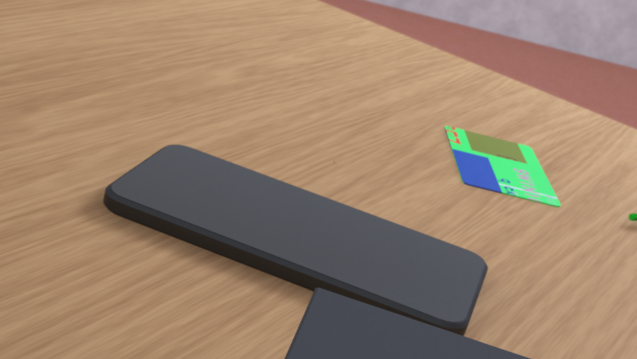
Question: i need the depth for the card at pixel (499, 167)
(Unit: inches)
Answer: 23.4

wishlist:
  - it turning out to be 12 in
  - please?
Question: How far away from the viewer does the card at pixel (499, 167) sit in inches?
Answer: 23.4

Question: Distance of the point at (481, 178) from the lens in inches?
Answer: 22.4

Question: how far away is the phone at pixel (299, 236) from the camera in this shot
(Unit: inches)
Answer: 17

